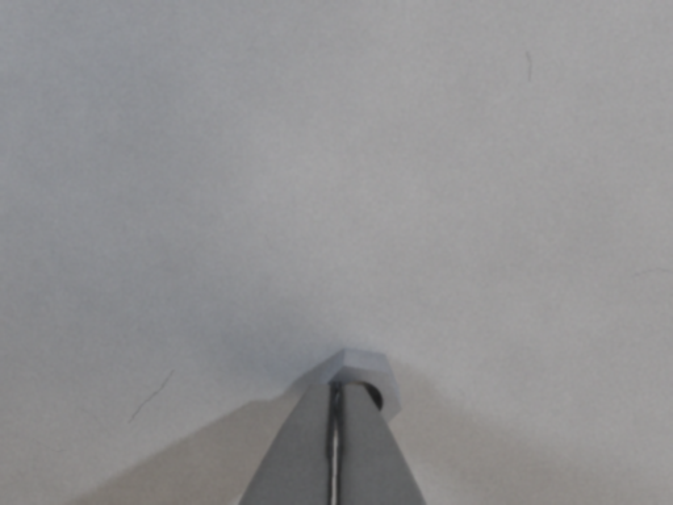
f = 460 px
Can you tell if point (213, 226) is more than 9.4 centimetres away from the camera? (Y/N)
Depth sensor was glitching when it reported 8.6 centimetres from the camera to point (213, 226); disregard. Y
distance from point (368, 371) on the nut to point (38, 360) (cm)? 9.6
